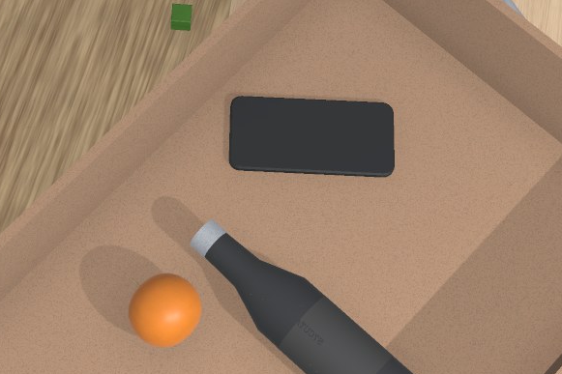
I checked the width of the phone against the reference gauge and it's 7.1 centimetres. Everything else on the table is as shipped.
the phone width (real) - 7.1 centimetres
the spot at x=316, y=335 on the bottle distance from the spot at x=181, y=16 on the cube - 33.9 centimetres
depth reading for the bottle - 117.5 centimetres
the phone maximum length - 15.1 centimetres
